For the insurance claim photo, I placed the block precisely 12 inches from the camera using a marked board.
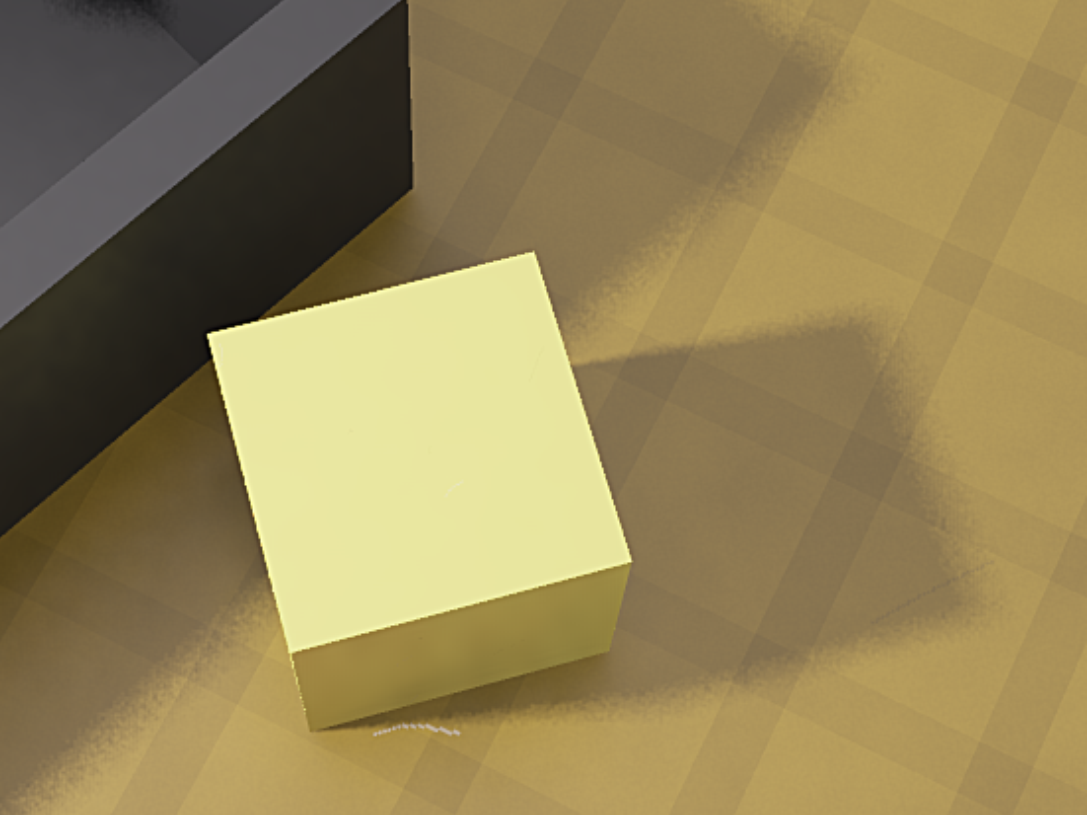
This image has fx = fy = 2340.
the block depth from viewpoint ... 12 inches
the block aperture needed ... 1.8 inches
